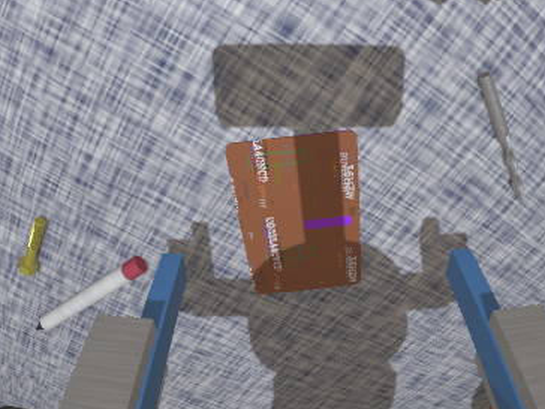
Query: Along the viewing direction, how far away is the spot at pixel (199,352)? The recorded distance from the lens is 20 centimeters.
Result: 20 centimeters
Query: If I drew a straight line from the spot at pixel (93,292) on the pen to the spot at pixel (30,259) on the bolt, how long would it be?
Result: 2.9 centimeters
